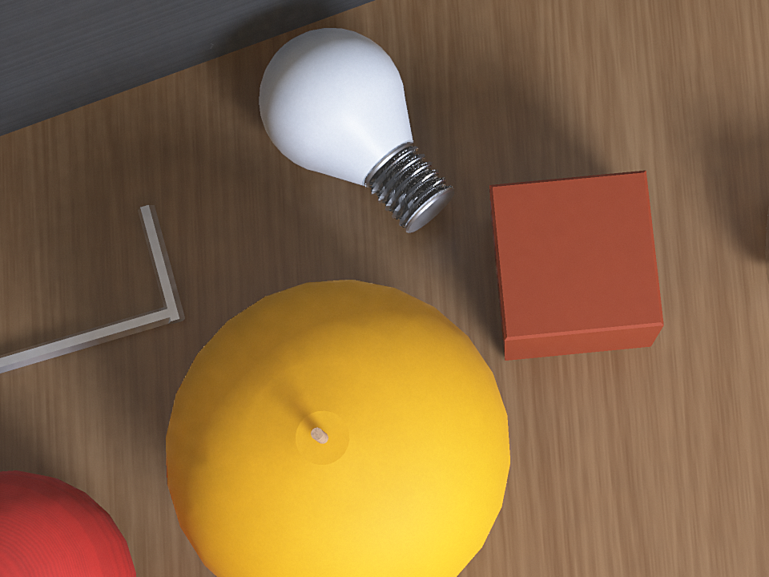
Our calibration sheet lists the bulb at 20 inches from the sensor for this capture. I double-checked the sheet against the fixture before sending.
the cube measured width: 1.9 inches
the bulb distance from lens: 20 inches
